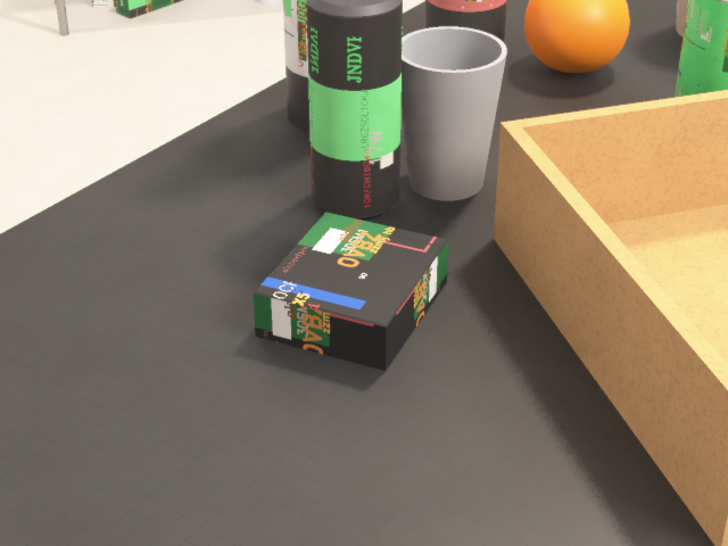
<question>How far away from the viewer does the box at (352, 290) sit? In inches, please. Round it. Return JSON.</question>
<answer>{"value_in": 26}</answer>
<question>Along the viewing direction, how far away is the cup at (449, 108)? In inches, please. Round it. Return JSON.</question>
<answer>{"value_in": 30}</answer>
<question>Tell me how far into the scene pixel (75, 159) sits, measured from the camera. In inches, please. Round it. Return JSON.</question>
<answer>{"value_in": 87}</answer>
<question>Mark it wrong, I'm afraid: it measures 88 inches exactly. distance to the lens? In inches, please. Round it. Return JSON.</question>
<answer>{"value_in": 88}</answer>
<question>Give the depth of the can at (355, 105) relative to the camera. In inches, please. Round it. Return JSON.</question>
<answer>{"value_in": 29}</answer>
